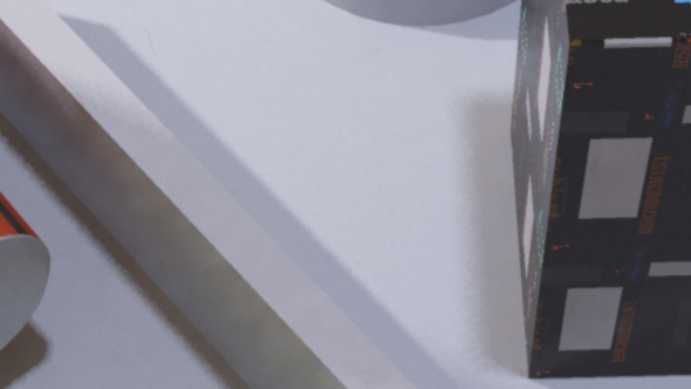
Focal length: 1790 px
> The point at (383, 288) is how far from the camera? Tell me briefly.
Somewhere near 57 centimetres.
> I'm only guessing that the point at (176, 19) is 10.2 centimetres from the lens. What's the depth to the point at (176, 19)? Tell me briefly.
About 63.4 centimetres from the camera.
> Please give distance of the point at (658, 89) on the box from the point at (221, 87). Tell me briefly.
Close to 22.2 centimetres.
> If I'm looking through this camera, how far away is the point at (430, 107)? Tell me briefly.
The camera is 60.9 centimetres from the point at (430, 107).
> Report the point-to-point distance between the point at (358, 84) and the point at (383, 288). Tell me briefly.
Estimated: 8.2 centimetres.
